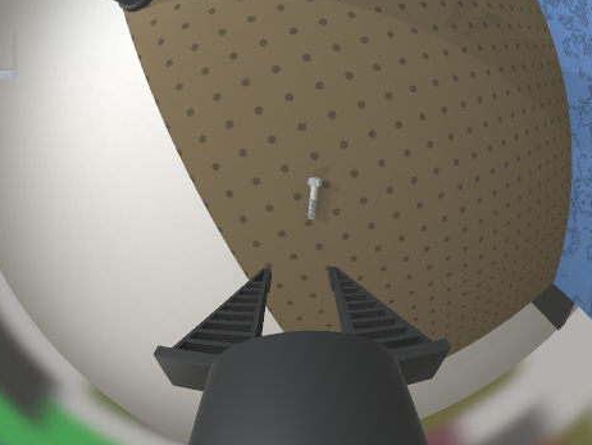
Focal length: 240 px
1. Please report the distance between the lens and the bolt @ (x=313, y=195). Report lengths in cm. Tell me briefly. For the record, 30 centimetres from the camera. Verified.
The answer is 30 cm.
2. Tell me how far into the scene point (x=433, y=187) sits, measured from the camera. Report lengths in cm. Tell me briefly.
The depth is 31.1 cm.
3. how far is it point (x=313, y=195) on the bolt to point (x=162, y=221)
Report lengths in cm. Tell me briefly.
I get 90.8 cm.
